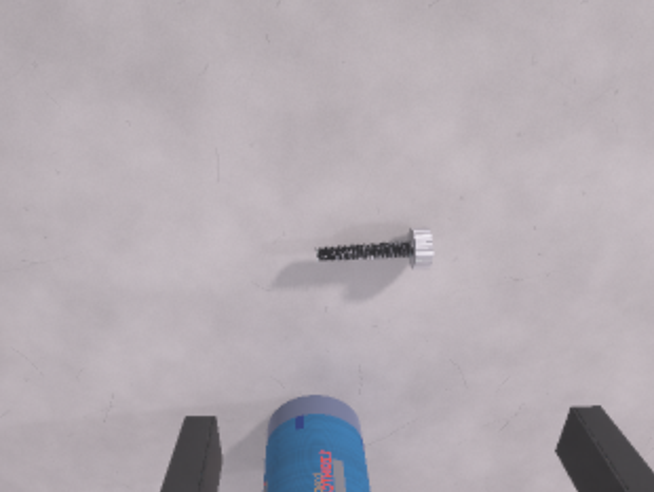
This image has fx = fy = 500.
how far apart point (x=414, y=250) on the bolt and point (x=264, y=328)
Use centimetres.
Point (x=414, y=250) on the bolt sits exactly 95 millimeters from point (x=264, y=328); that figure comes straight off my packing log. 9.5
